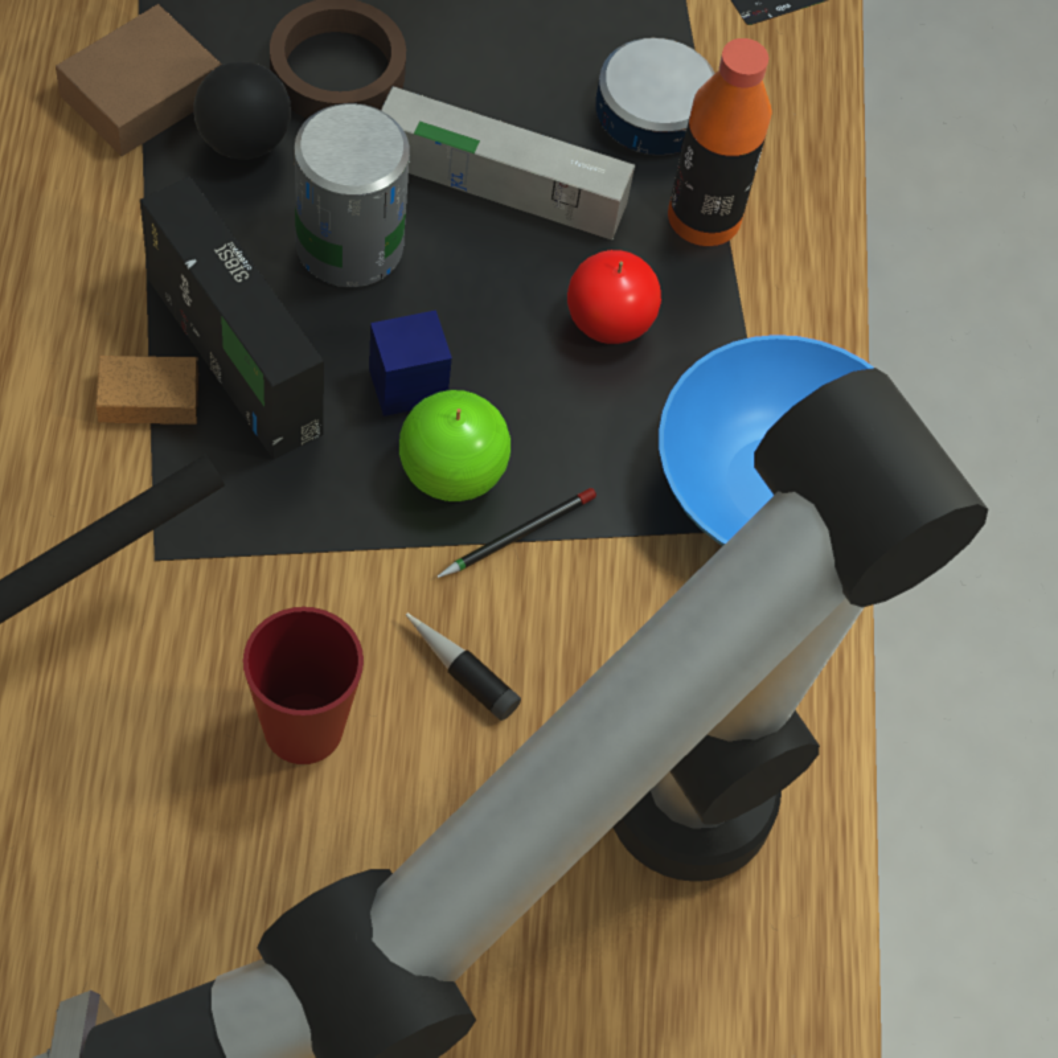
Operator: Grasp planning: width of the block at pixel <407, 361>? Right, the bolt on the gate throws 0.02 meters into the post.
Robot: 0.05 meters.
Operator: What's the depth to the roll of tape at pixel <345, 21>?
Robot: 1.62 meters.
